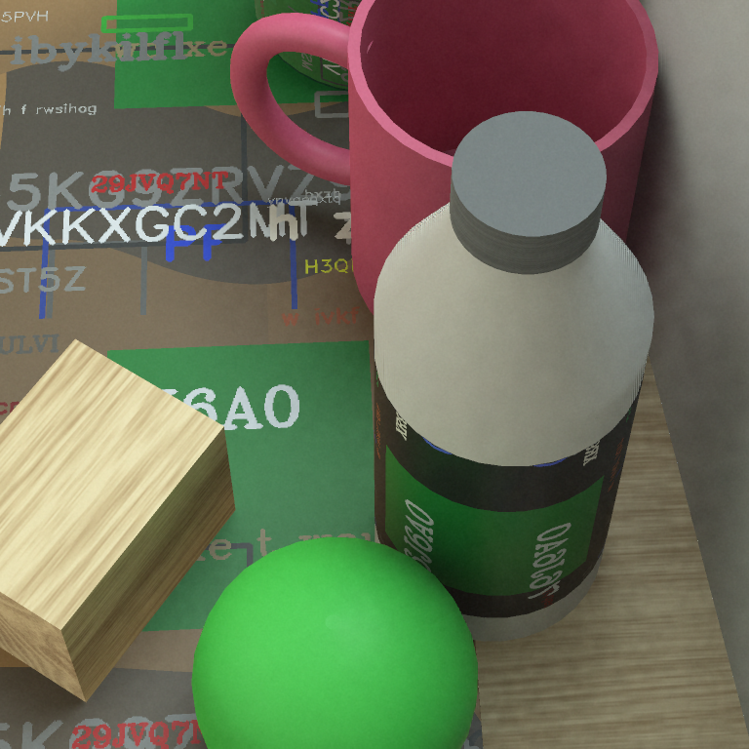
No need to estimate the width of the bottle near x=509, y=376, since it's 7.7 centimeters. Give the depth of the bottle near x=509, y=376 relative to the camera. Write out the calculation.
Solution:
Real size = 7.7 cm (as stated)
Endpoints: (374, 376), (643, 376)
Size in pixels = 643 - 374 = 269 px
Focal length: about 1960 px
Distance = focal length * real size / size in pixels = 1960 * 7.7 / 269 = 56.1 cm
